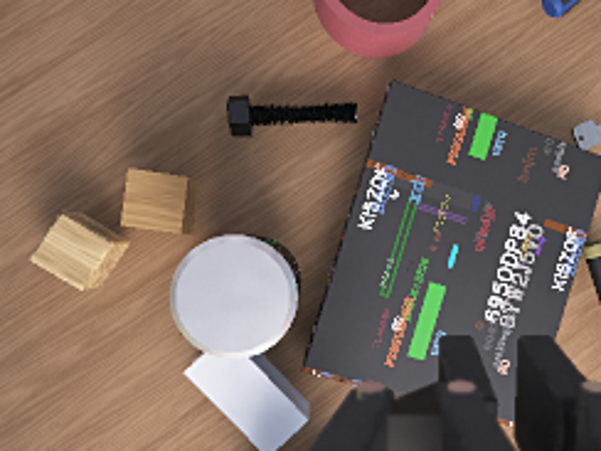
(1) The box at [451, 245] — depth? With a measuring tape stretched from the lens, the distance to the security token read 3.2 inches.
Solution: Seen from the camera, the box at [451, 245] lies at a depth of 15.4 inches.
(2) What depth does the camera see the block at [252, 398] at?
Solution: Relative to the camera, the block at [252, 398] sits at a depth of 15 inches.
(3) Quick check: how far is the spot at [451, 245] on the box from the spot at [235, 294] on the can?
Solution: The Euclidean distance from the spot at [451, 245] on the box to the spot at [235, 294] on the can measures 6.6 inches.
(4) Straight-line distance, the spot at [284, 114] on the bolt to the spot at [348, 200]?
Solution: Going straight from the spot at [284, 114] on the bolt to the spot at [348, 200] covers 3 inches.
